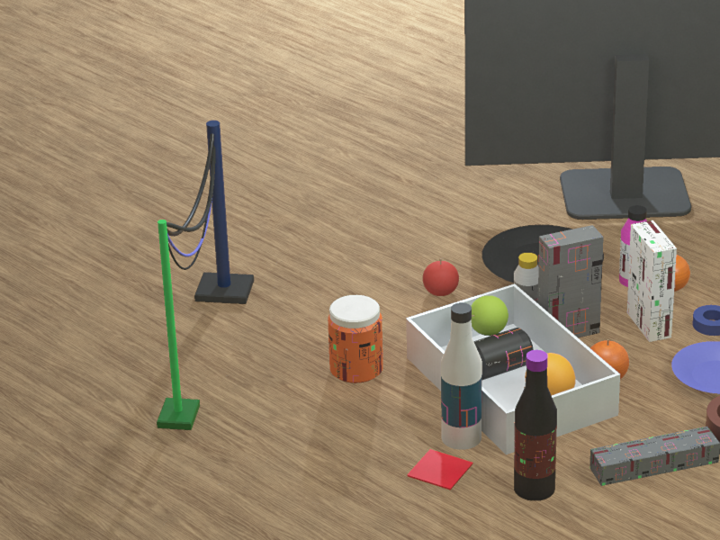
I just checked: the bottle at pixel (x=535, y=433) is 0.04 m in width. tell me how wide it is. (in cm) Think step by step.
Real span = 4.0 cm (as stated)
Answer: 4.0 cm
